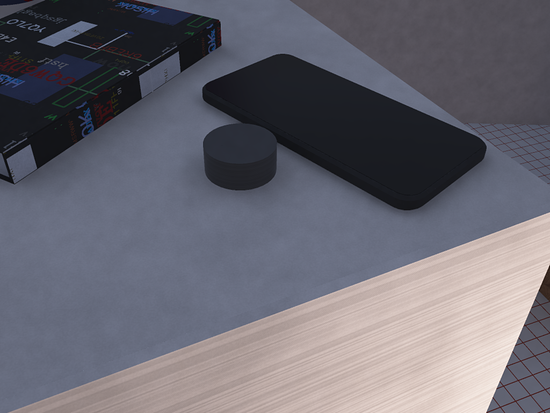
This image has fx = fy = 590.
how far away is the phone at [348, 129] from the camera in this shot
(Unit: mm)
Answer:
303 millimetres
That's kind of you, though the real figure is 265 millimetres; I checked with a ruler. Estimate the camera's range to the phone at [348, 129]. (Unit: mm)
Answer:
265 millimetres
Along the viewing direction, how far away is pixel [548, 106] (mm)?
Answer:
2590 millimetres
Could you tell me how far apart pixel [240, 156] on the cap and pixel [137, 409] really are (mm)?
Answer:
101 millimetres
